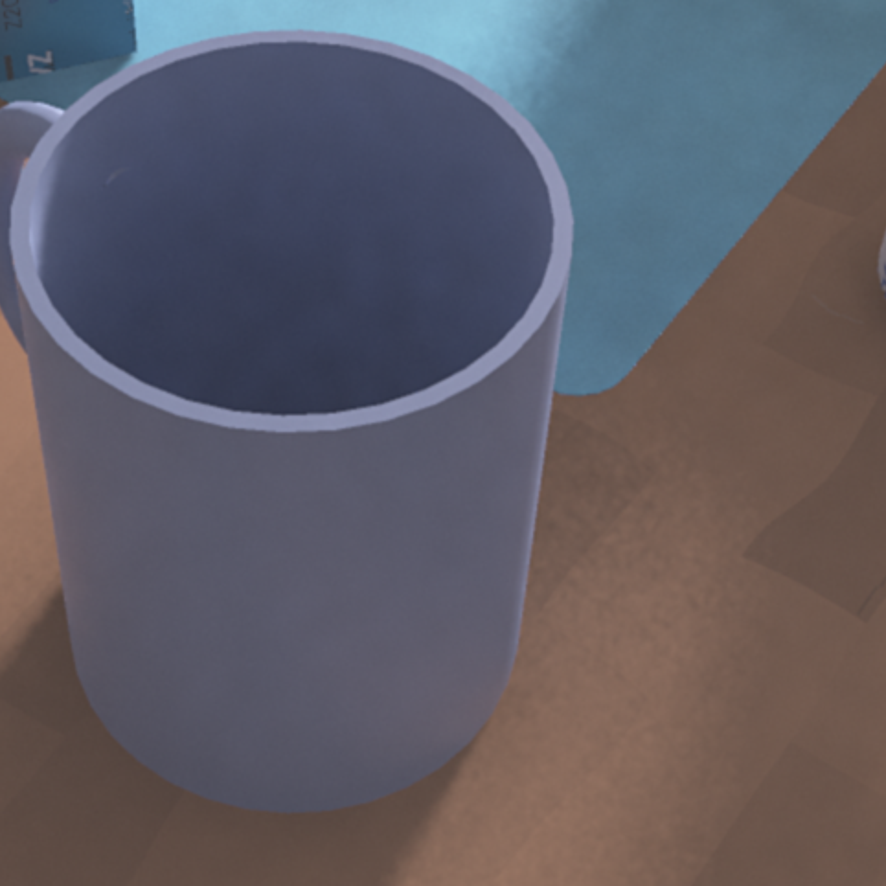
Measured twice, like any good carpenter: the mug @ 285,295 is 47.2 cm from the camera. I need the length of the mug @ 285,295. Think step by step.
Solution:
Depth ≈ 47.2 cm (given)
Edges: (229, 36), (405, 787)
Size in pixels = √((405 - 229)² + (787 - 36)²) = 771 px
Focal length ≈ 2130 px
Actual size = depth · size in pixels / focal length = 47.2 · 771 / 2130 = 17.1 cm
